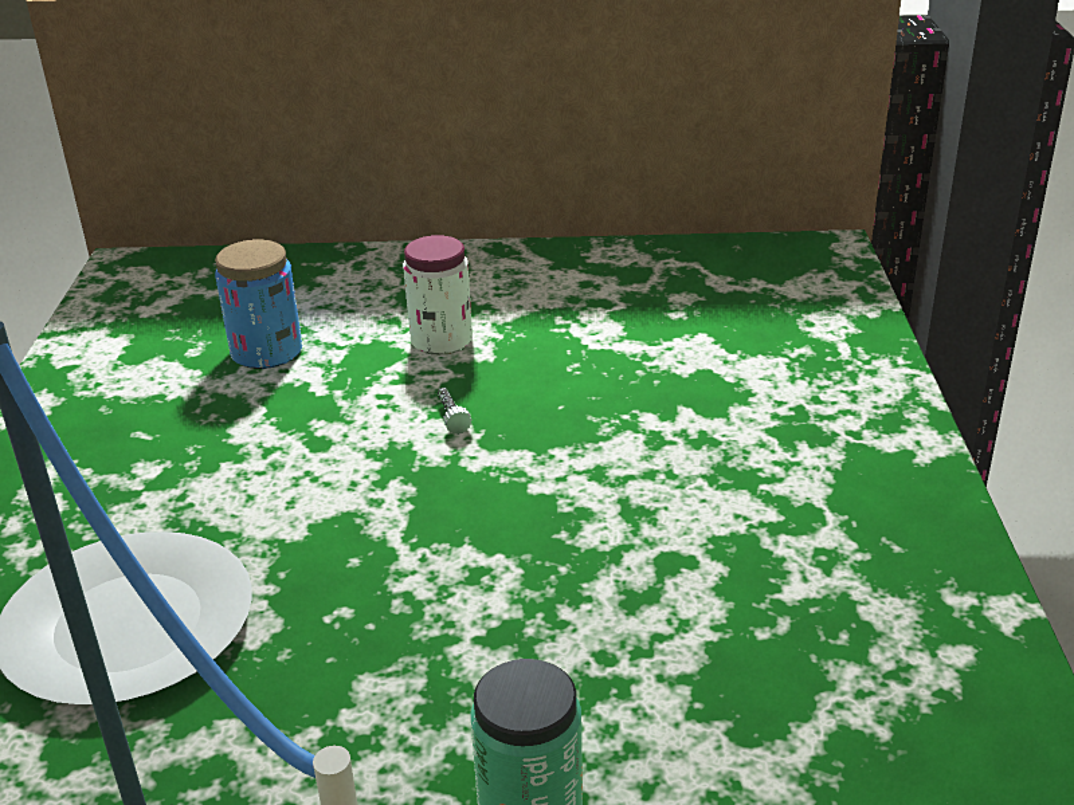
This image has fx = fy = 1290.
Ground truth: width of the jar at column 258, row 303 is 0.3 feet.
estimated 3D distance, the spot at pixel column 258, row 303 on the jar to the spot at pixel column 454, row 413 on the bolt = 1 foot
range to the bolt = 5 feet
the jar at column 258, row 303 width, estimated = 0.3 feet
